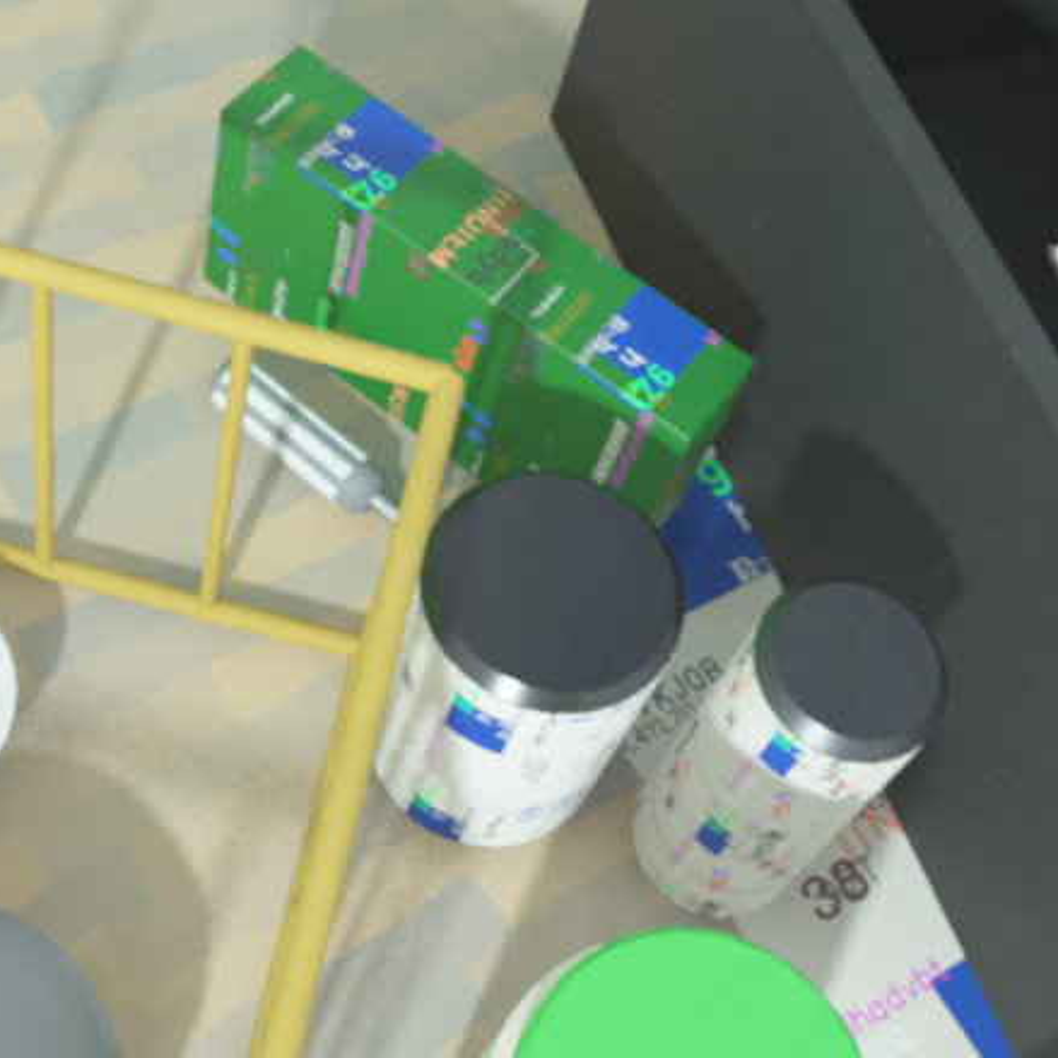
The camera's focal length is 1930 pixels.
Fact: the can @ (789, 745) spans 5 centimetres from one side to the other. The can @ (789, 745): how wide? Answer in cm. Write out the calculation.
True size: about 5.0 cm (given)
So the width is 5.0 cm.
